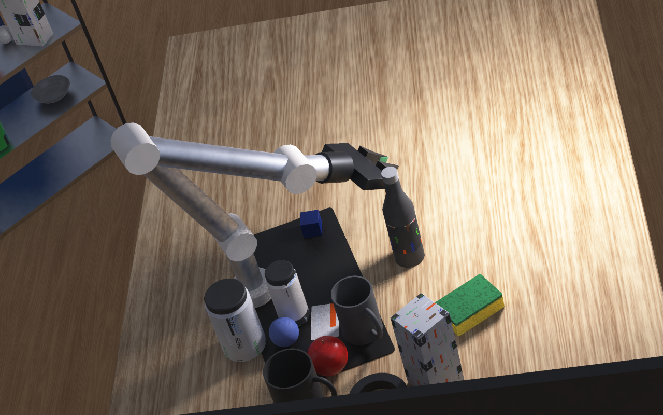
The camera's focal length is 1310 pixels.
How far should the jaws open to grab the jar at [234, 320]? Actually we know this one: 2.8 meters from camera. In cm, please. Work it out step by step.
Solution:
Depth ≈ 280.0 cm (as stated)
Edges: (213, 328), (256, 312)
Span in the image = √((256 − 213)² + (328 − 312)²) = 46 px
Real span = depth × span in the image ÷ focal length = 280.0 × 46 ÷ 1310 = 9.8 cm
